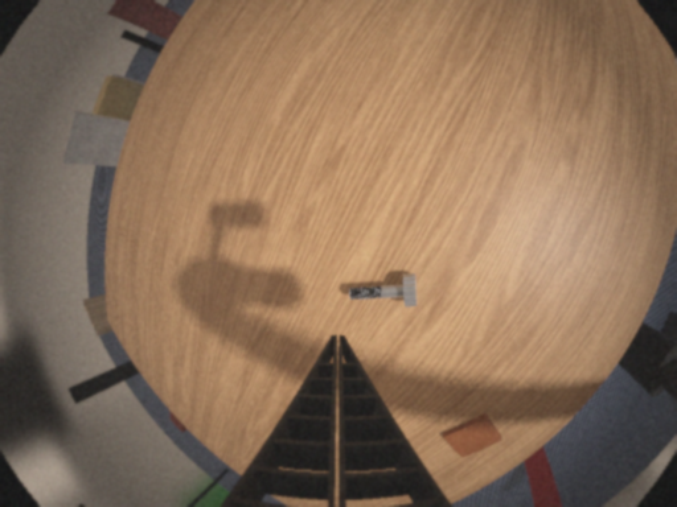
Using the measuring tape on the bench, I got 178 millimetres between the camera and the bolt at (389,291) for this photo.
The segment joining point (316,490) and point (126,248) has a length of 525 millimetres.
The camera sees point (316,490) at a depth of 36 millimetres.
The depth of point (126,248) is 352 millimetres.
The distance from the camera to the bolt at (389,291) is 178 millimetres.
